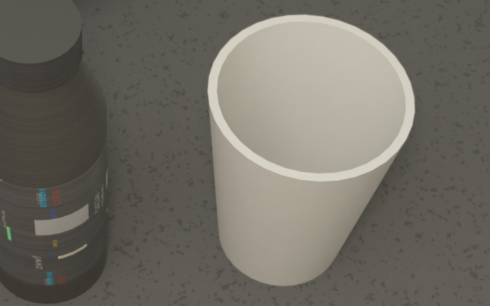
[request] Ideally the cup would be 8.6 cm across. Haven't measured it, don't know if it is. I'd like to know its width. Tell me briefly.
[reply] roughly 6.8 cm
